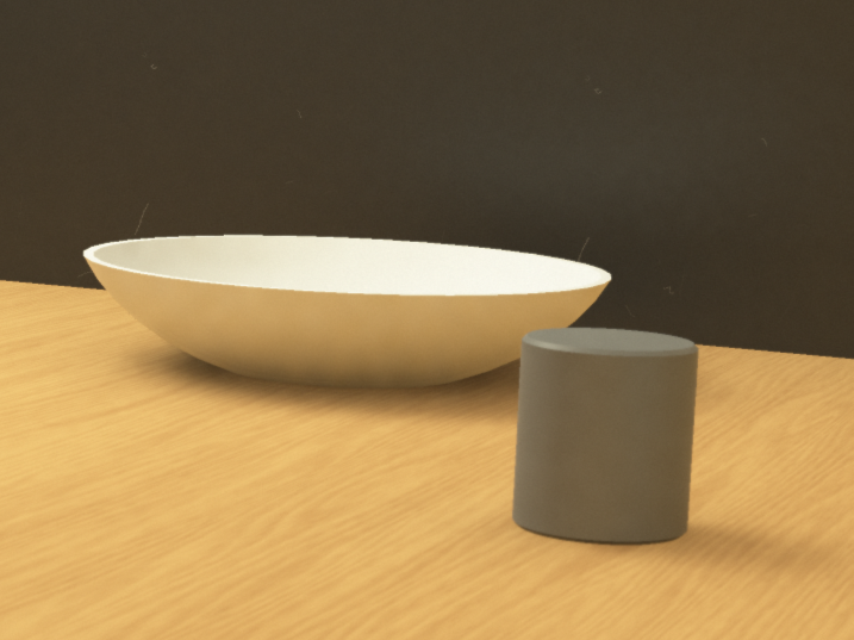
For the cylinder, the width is 3.8 cm.
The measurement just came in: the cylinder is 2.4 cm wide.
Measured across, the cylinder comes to 2.4 cm.
